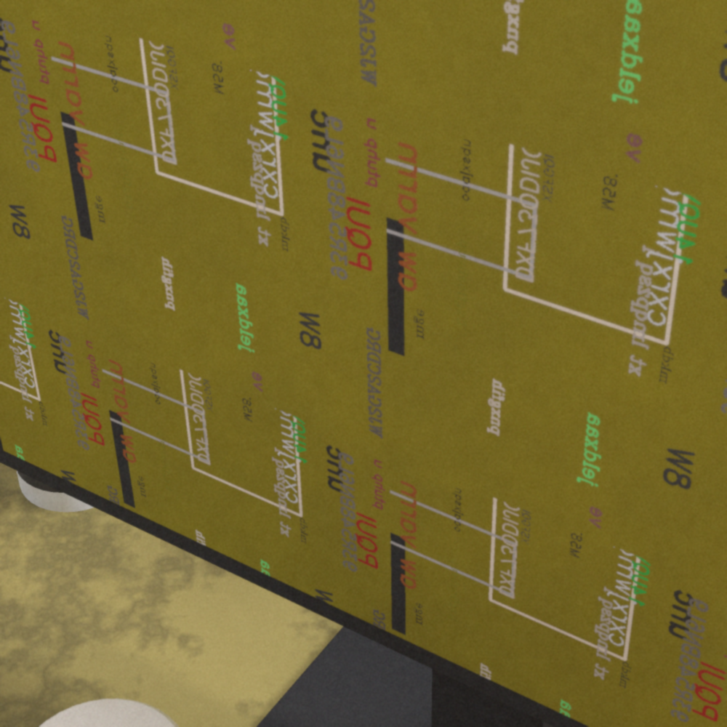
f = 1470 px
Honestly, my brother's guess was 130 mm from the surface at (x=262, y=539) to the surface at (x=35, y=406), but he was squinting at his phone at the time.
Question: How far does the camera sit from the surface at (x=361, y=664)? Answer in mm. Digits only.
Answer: 736

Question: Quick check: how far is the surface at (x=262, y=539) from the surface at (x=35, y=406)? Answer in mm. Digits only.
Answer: 133

